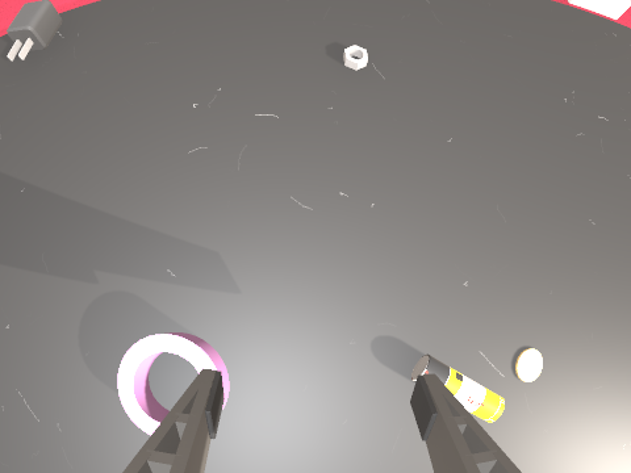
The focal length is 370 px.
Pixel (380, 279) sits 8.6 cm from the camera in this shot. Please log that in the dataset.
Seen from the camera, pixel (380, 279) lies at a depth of 8.6 cm.
